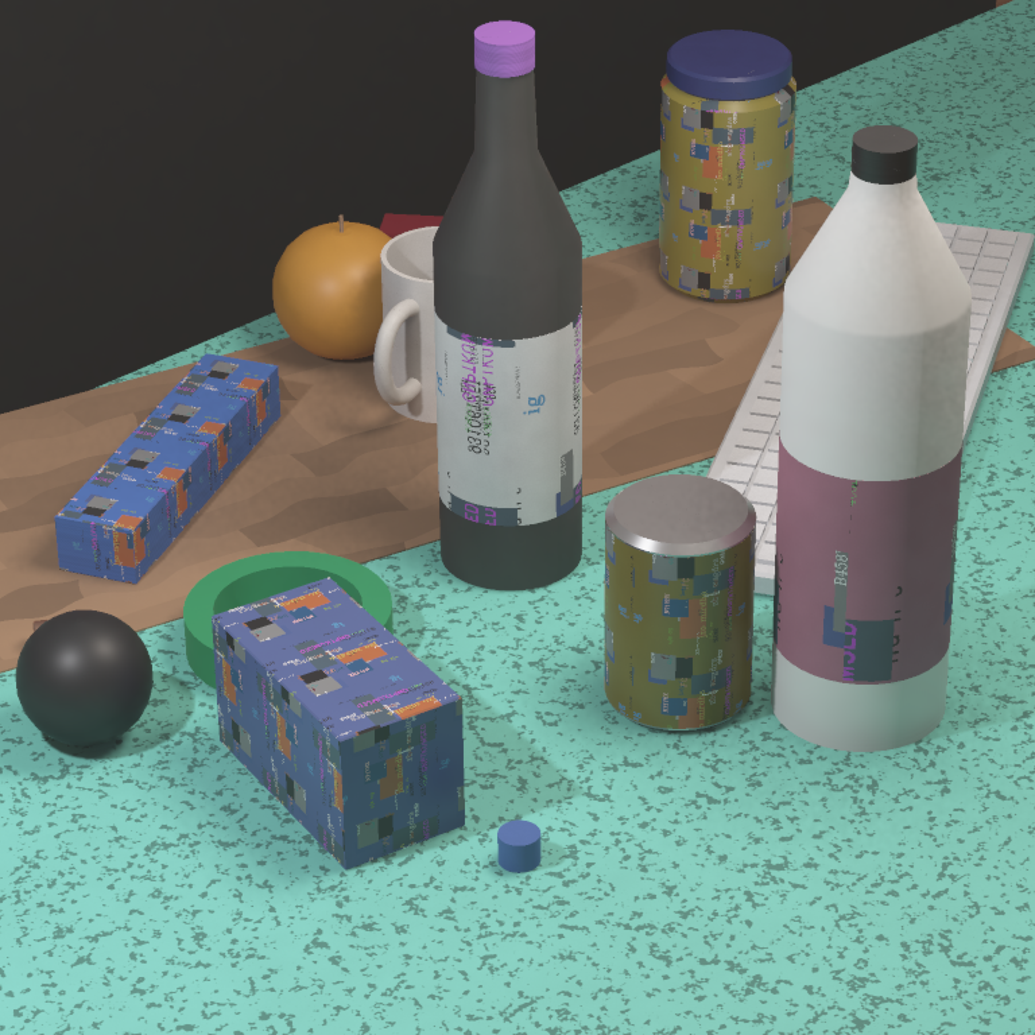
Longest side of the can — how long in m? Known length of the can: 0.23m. 0.23
